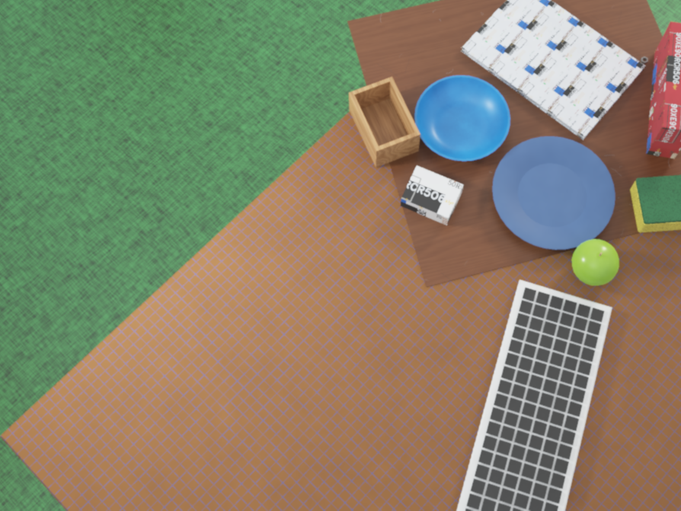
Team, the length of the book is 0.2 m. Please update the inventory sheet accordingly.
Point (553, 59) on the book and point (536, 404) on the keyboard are 0.5 m apart.
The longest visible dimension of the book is 0.2 m.
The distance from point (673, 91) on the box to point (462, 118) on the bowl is 0.3 m.
